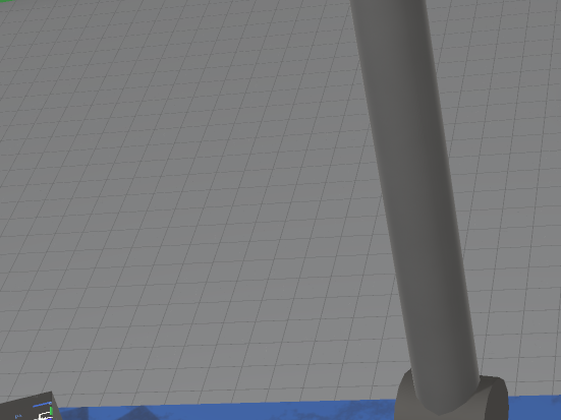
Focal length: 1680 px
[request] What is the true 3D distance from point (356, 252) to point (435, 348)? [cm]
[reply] 176.5
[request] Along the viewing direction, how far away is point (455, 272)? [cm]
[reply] 108.3
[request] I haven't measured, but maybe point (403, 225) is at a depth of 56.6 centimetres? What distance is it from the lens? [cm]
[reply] 106
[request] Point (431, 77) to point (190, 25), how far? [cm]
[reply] 268.2
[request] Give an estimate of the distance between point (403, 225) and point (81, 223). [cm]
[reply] 210.7
